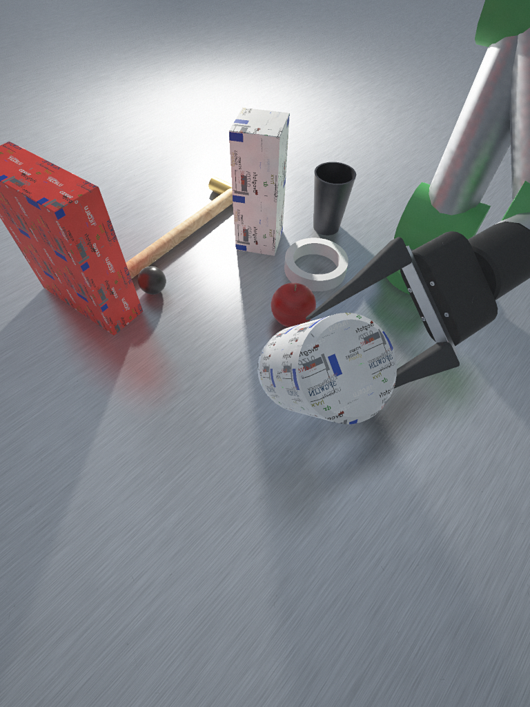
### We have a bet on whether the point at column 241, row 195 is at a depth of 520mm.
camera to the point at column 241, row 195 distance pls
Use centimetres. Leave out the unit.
59.5

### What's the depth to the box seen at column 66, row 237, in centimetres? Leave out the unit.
43

